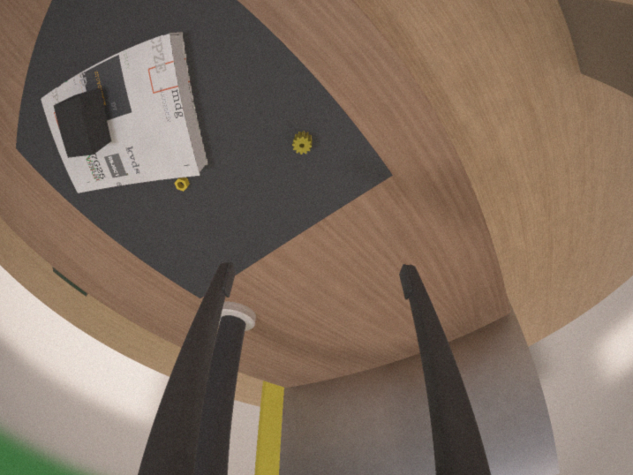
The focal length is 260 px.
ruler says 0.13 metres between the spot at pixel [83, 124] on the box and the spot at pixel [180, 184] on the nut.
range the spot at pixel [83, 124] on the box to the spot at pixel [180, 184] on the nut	0.13 metres
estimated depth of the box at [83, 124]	0.15 metres
